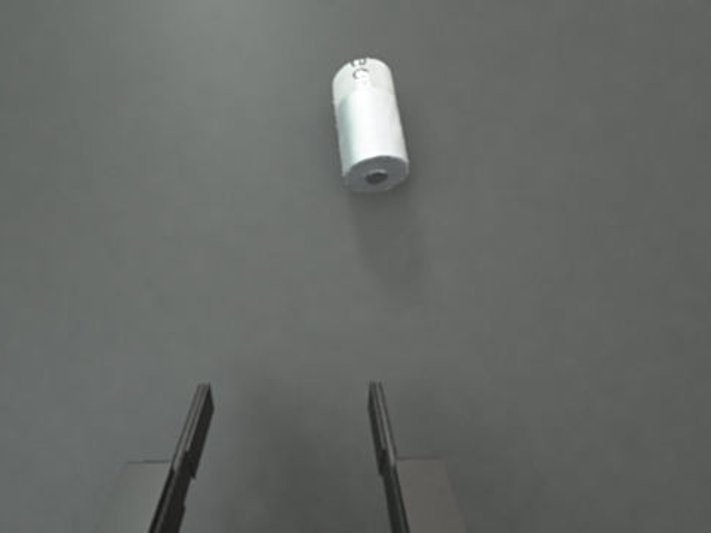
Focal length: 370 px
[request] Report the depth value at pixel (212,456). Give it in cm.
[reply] Relative to the camera, pixel (212,456) sits at a depth of 14.9 centimeters.
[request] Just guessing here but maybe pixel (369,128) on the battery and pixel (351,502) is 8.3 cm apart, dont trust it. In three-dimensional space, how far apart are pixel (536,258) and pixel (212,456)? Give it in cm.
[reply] Pixel (536,258) and pixel (212,456) are 18.4 centimeters apart.
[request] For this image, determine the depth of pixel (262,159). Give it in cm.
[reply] The z-distance from the camera to pixel (262,159) is 20.4 centimeters.
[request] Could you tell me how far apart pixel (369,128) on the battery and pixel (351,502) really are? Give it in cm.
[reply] Going straight from pixel (369,128) on the battery to pixel (351,502) covers 16.5 centimeters.
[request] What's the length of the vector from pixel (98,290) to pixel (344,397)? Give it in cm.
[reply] As the crow flies, pixel (98,290) to pixel (344,397) is 12.5 centimeters.
